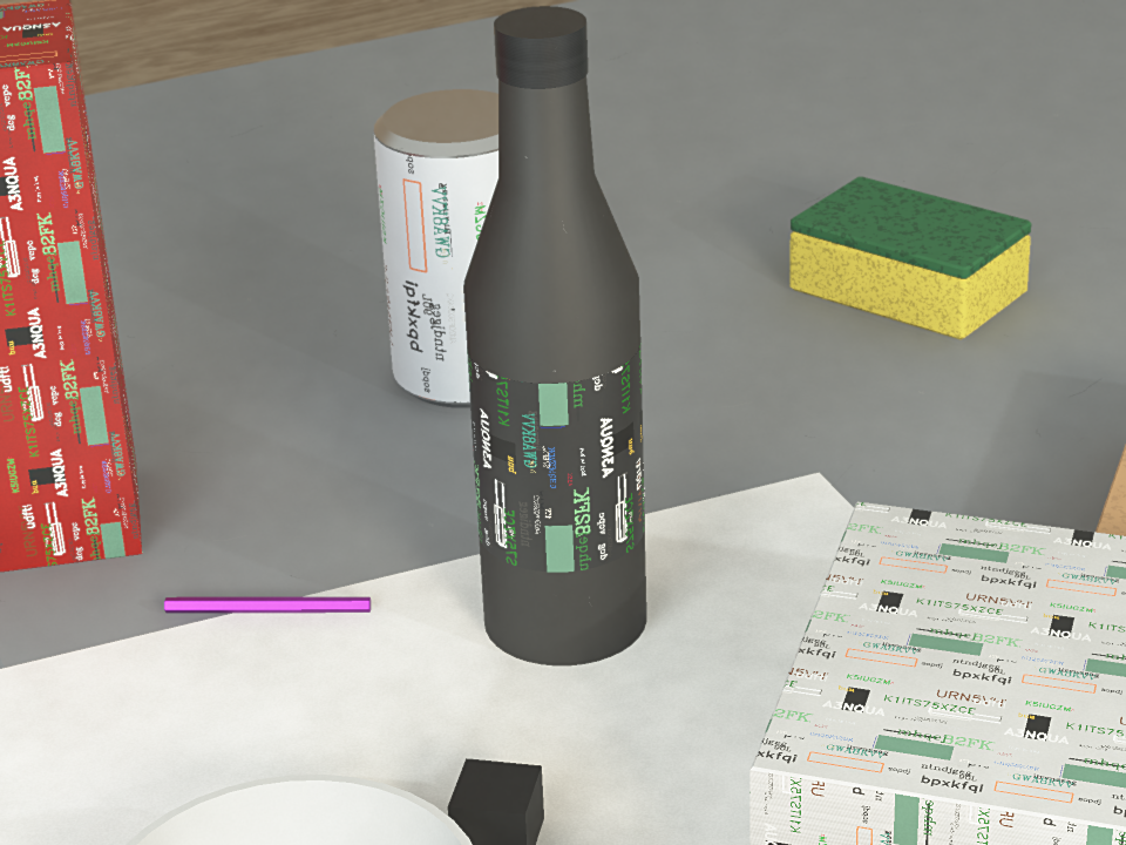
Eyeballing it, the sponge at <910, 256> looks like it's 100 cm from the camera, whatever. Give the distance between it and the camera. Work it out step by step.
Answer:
Physical size ≈ 11.1 cm
Edge pixels: (790, 226), (1026, 288)
Size in the image = √((1026 - 790)² + (288 - 226)²) = 244 px
Focal length ≈ 2430 px
Distance = focal length × physical size / size in the image = 2430 × 11.1 / 244 = 110.5 cm
